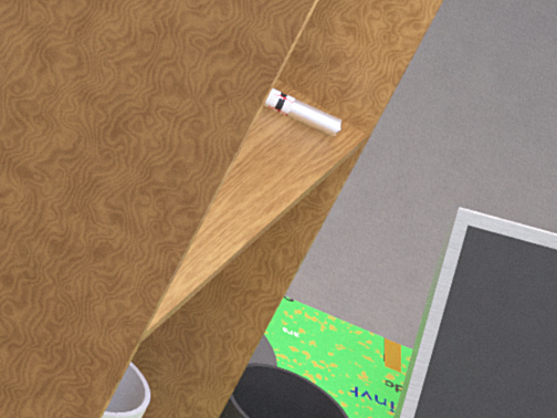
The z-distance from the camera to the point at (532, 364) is 2.28 m.
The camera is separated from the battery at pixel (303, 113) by 2.02 m.
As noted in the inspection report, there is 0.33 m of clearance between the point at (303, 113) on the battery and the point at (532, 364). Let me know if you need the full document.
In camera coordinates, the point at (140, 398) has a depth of 2.11 m.
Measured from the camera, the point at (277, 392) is 2.22 m away.
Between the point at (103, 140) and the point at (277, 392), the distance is 0.51 m.
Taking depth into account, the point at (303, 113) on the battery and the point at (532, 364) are 0.33 m apart.
